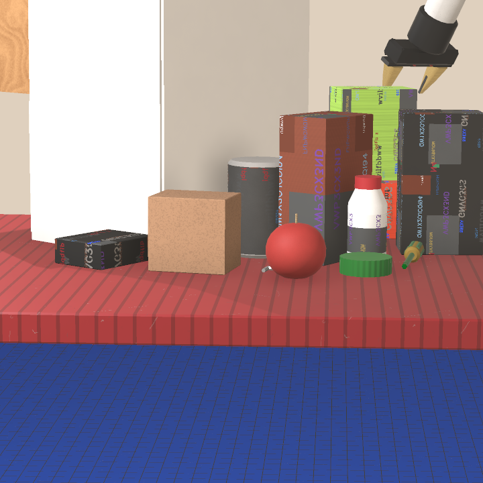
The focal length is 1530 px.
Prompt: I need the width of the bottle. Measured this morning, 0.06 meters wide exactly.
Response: It's 0.06 meters, as stated.

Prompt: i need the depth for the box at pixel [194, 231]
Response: That's 2.27 meters.

